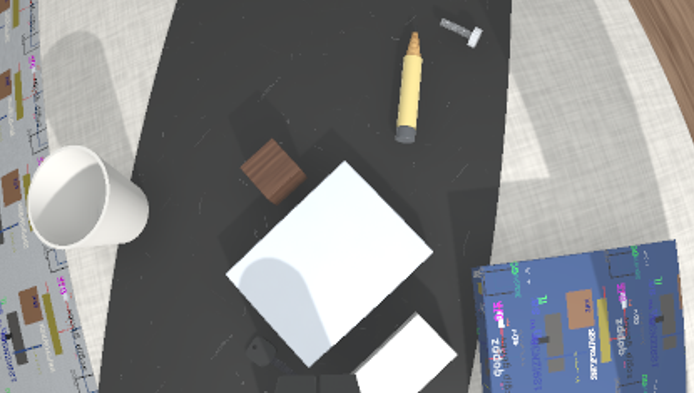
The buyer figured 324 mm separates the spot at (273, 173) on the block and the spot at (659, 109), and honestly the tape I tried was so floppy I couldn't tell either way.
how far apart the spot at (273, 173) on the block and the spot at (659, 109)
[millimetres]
approximately 378 mm

